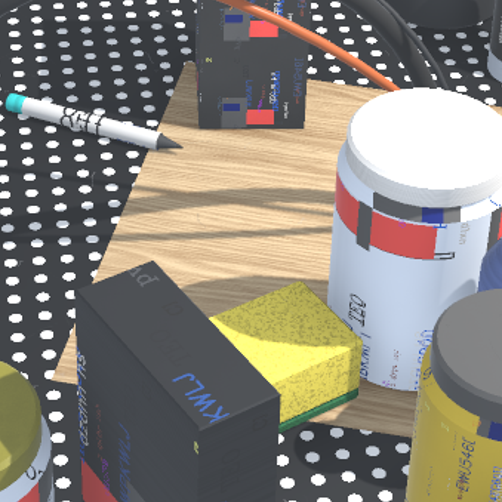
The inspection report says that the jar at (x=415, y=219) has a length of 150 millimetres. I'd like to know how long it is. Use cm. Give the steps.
Actual span ≈ 15.0 cm (your figure)
No estimate is needed, so the answer is 15.0 cm.
